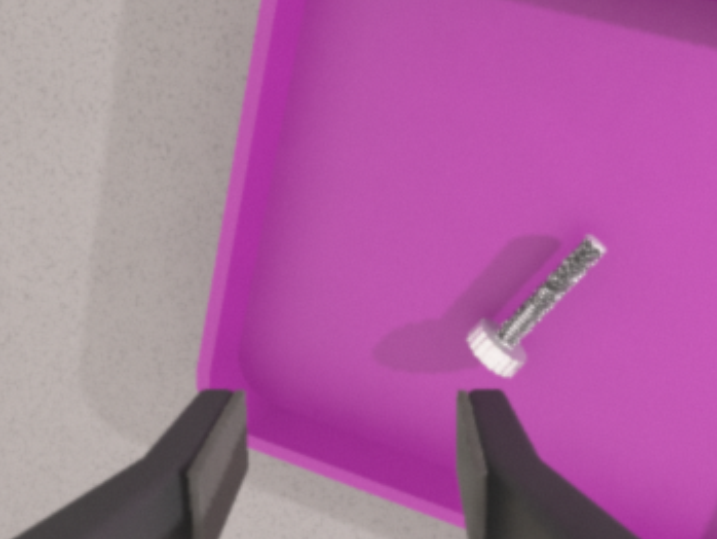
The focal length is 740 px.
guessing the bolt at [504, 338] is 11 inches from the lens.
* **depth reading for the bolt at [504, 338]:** 11.4 inches.
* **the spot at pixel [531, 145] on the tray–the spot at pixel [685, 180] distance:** 2.3 inches.
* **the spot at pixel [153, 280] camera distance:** 13.8 inches.
